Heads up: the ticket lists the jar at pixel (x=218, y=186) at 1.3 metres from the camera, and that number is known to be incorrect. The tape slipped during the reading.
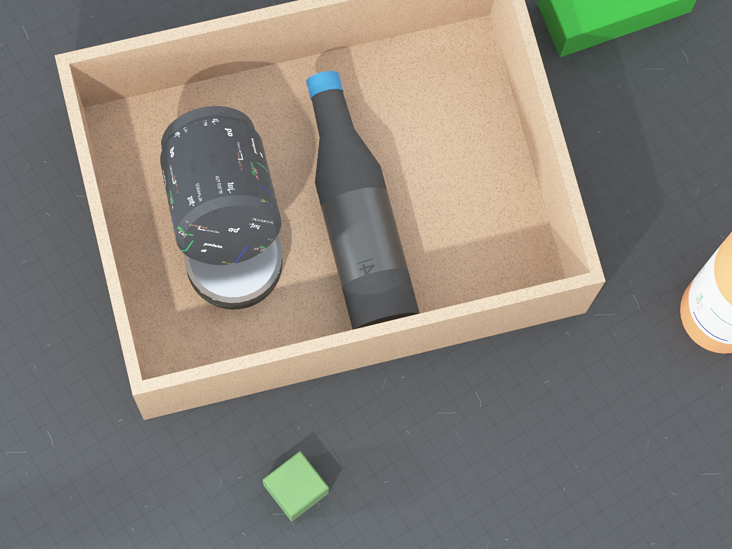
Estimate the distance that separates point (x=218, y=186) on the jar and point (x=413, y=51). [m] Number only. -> 0.3
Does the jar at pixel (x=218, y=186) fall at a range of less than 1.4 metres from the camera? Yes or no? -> no
